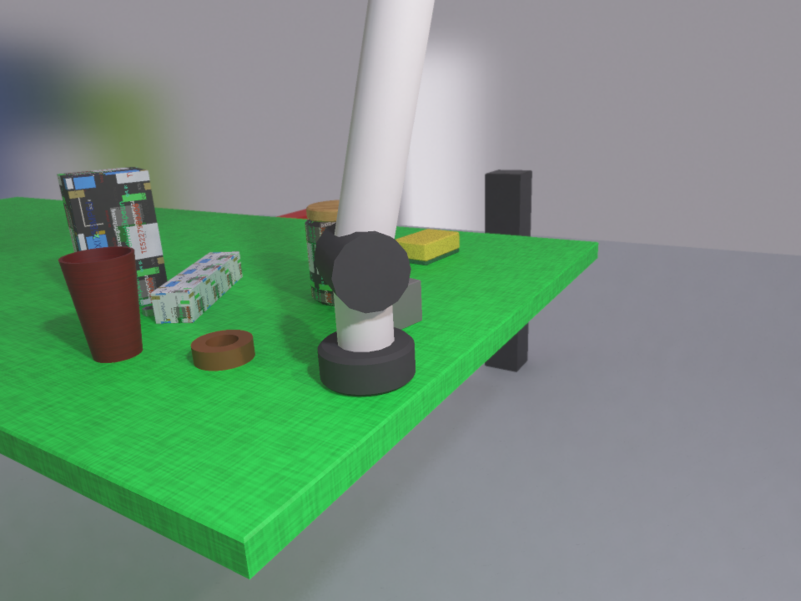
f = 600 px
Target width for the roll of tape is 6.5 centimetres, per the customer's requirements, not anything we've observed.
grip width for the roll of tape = 5.8 centimetres
